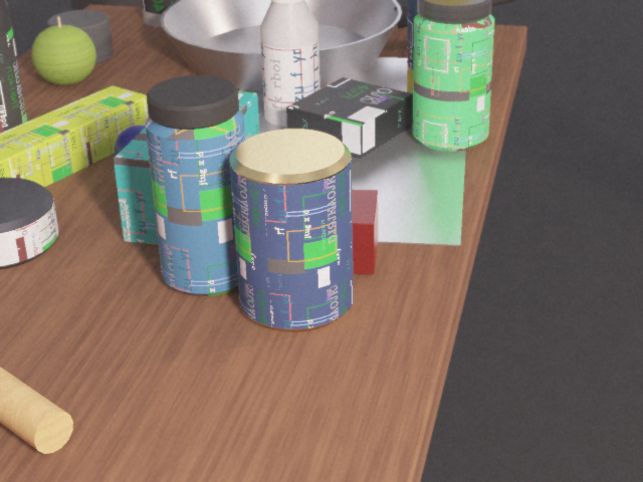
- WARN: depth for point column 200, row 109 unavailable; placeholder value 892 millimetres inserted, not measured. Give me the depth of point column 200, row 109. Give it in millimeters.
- 684 millimetres
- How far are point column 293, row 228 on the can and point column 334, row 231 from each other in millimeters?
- 27 millimetres
